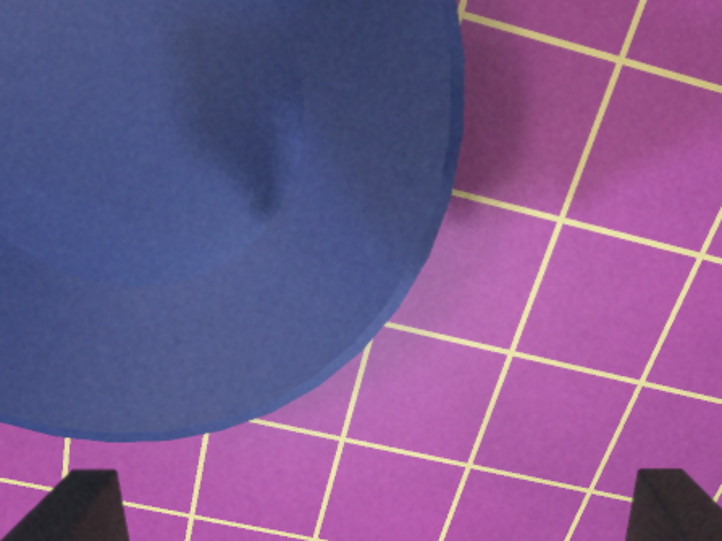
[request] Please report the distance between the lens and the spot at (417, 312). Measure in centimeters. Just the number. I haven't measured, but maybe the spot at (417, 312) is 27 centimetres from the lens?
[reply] 16.3
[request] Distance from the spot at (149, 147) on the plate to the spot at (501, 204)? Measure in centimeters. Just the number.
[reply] 9.5
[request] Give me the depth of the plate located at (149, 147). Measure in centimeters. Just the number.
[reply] 14.6
